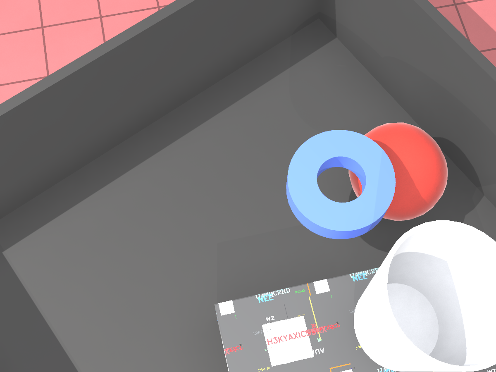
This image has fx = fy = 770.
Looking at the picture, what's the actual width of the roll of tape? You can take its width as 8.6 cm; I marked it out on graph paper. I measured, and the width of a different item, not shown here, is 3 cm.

8.6 cm

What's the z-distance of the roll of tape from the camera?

That's 62.3 cm.

